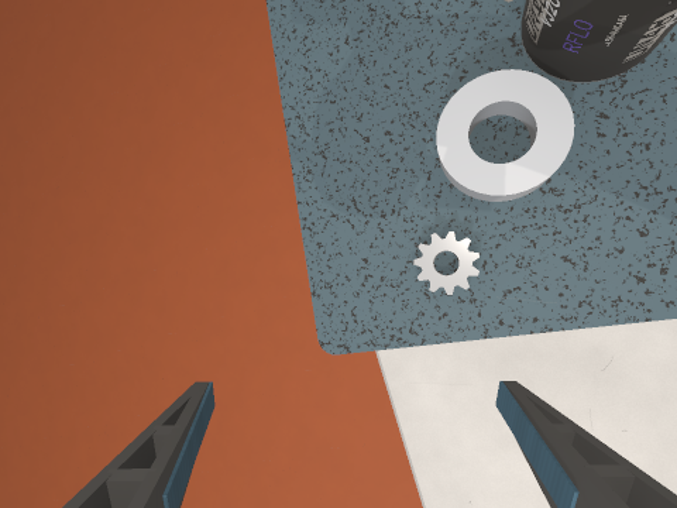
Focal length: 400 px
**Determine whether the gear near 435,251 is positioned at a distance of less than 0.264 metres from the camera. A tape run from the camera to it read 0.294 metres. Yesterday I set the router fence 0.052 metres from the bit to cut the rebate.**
no

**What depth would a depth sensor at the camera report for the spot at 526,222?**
0.288 metres

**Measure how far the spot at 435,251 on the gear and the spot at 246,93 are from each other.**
1.303 metres

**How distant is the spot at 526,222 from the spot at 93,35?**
1.966 metres

